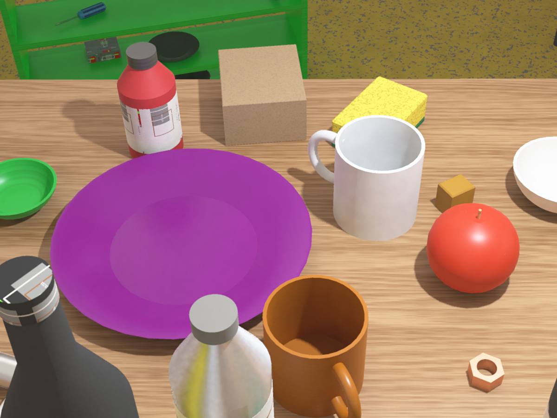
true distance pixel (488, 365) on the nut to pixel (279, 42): 1.676 m
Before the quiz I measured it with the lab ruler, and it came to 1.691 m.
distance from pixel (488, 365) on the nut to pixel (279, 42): 1.691 m
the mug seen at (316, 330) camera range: 0.752 m
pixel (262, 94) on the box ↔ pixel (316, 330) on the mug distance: 0.288 m
